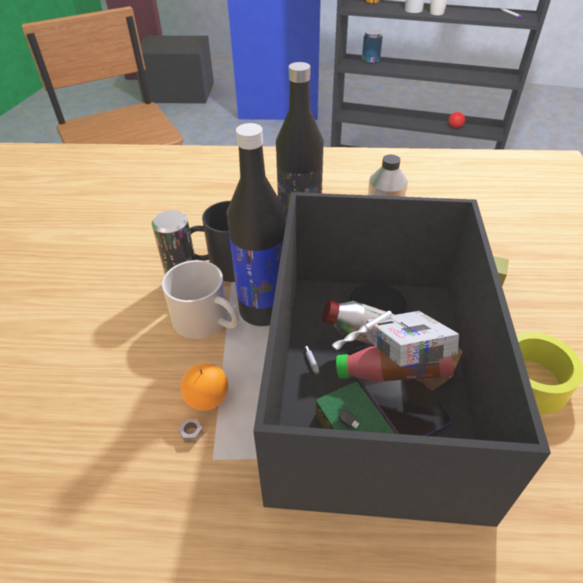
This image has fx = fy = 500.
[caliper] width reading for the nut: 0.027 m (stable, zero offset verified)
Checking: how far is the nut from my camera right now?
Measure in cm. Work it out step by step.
Actual size = 2.7 cm (given)
Opposite edges: (181, 435), (201, 425)
Size in pixels = √((201 - 181)² + (435 - 425)²) = 22 px
Depth = focal length × actual size / size in pixels = 500 × 2.7 / 22 = 61.4 cm
